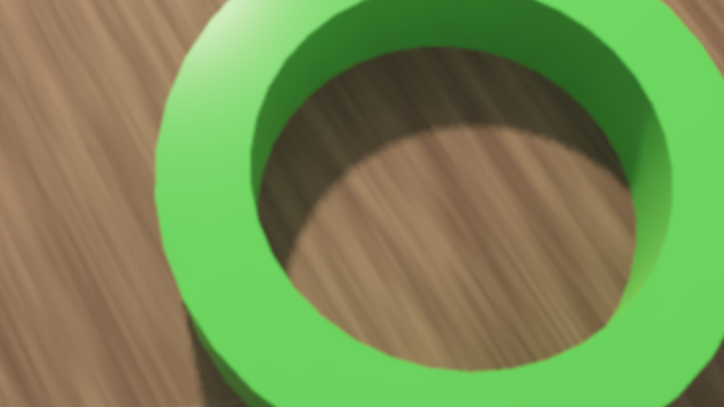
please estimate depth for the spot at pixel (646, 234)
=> Approximately 7.7 inches
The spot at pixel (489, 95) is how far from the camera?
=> Approximately 8.4 inches
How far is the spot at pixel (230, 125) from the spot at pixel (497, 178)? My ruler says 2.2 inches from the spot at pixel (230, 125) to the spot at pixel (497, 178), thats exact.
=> 2.2 inches
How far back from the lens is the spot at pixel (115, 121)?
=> Approximately 8.1 inches
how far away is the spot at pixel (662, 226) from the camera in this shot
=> Approximately 7.1 inches
